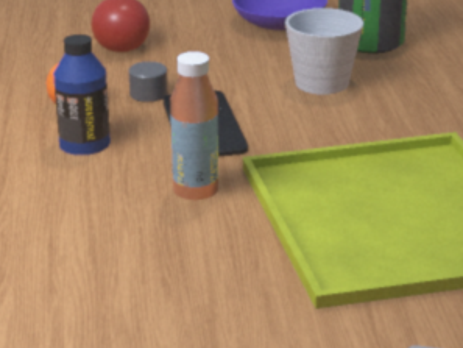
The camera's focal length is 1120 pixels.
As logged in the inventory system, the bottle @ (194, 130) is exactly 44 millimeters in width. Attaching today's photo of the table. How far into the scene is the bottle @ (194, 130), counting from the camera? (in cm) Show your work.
Real size: about 4.4 cm (your figure)
Endpoints: (172, 125), (217, 125)
Apparent size = 217 - 172 = 45 px
Depth = focal length * real size / apparent size = 1120 * 4.4 / 45 = 109.5 cm
